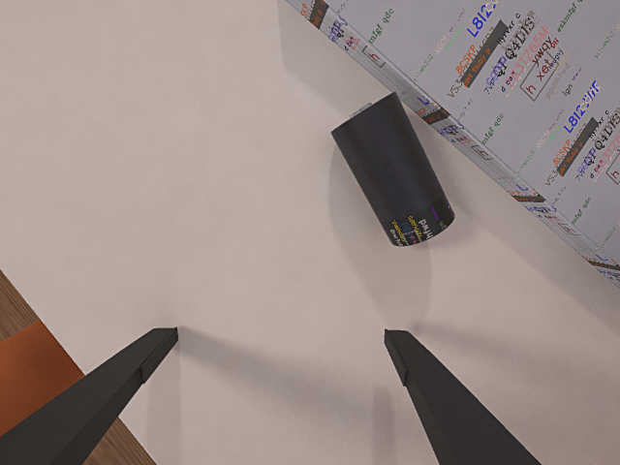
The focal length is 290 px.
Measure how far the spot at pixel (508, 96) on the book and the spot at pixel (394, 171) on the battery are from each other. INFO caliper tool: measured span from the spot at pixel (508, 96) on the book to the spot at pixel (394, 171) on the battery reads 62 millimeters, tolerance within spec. 62 millimeters
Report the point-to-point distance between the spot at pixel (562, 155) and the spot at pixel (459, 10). approximately 73 millimeters
